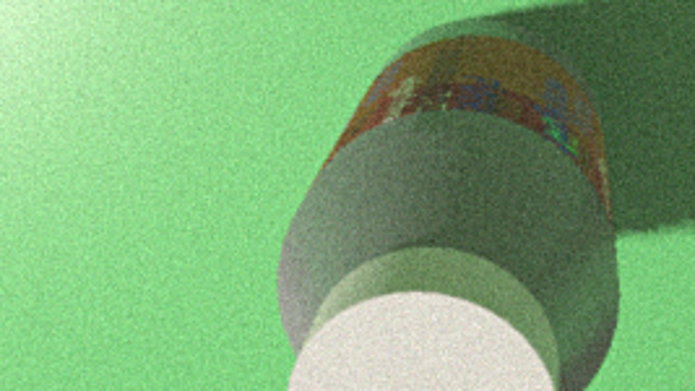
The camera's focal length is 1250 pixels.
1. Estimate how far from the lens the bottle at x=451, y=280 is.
About 13.6 cm.
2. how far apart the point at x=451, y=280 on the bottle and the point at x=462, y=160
About 2.5 cm.
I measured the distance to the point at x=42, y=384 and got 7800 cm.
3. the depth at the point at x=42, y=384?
7800 cm can't be right. It looks like about 27 cm.
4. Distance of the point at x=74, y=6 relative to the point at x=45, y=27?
About 0.7 cm.
